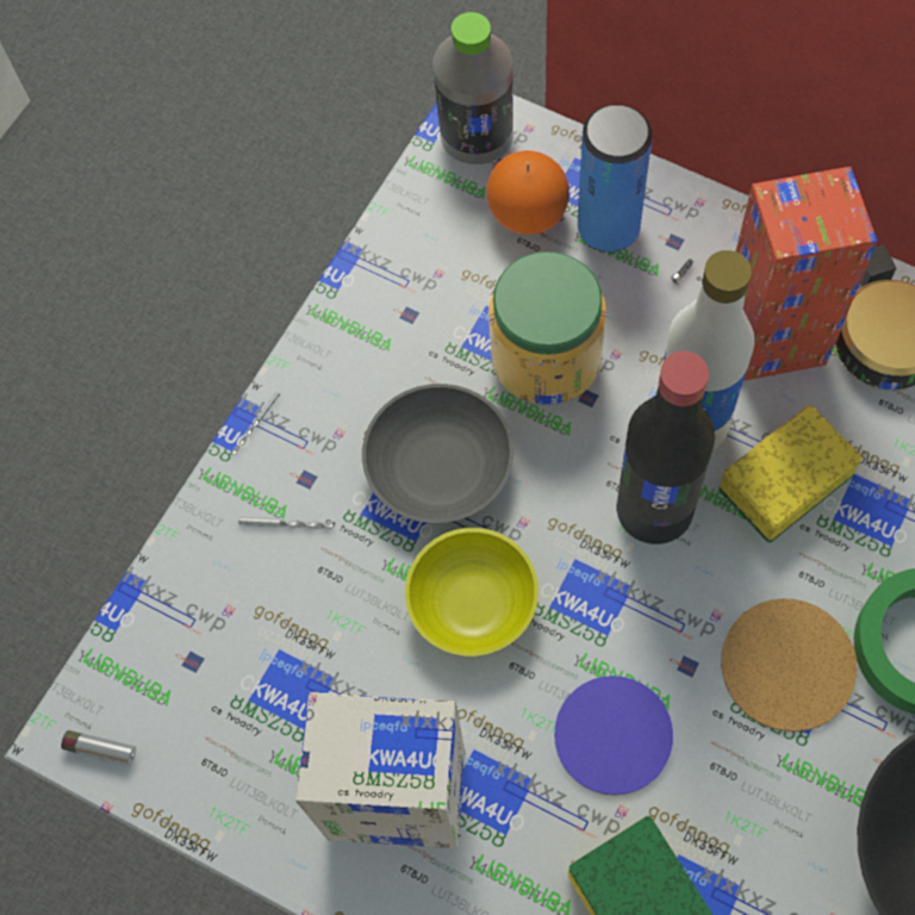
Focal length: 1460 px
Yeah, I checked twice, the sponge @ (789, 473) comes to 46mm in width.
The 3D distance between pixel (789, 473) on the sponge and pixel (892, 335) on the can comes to 107mm.
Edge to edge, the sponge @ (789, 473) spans 46mm.
